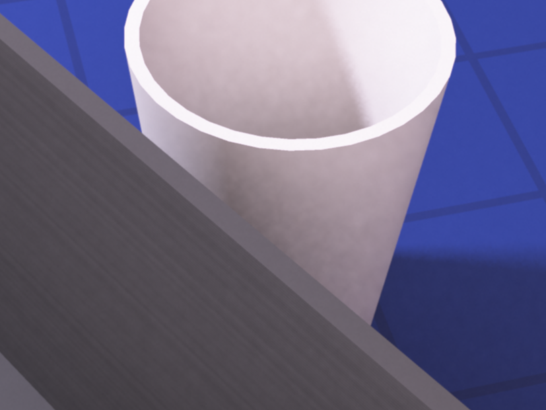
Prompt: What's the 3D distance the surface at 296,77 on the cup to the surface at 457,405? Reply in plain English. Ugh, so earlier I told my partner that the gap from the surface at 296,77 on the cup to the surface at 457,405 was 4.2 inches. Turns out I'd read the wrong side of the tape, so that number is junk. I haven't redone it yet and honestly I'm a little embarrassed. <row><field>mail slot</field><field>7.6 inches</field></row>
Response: Approximately 6 inches.

